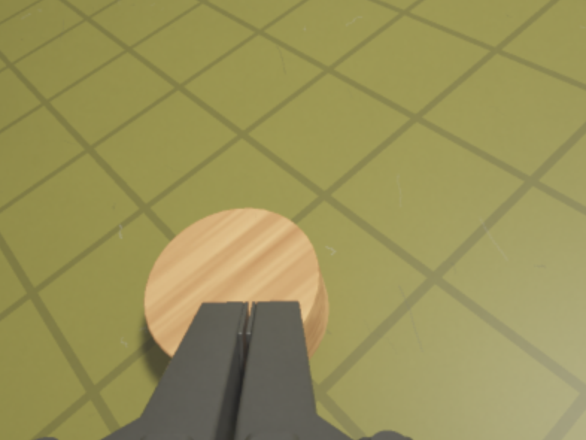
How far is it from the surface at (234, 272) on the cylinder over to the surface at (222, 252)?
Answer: 9 mm.
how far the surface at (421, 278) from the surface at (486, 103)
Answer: 90 mm.
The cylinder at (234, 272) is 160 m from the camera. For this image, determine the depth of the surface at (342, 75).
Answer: 241 mm.
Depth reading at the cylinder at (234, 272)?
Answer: 160 m can't be right. It looks like about 159 mm.
